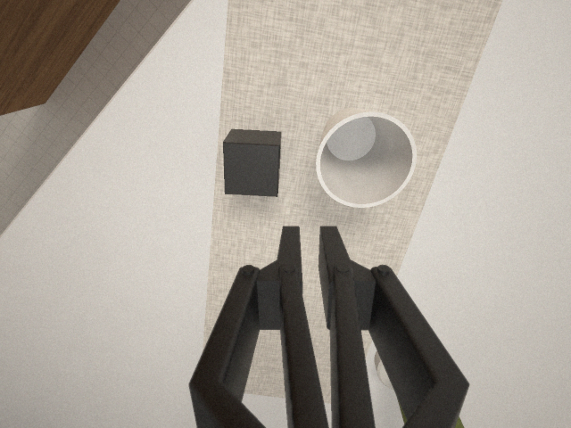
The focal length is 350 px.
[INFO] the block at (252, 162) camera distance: 287 millimeters
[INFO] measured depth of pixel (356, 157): 327 millimeters
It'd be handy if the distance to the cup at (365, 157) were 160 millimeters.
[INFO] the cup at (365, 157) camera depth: 323 millimeters
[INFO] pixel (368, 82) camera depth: 301 millimeters
